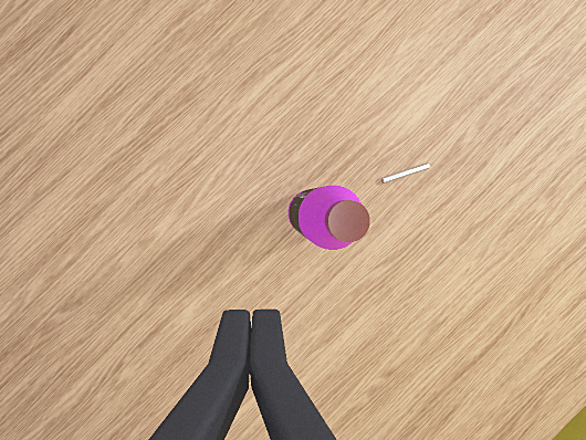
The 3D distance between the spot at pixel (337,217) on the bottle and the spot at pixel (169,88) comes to 0.27 m.
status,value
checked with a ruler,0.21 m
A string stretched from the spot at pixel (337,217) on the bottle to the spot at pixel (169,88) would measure 0.21 m.
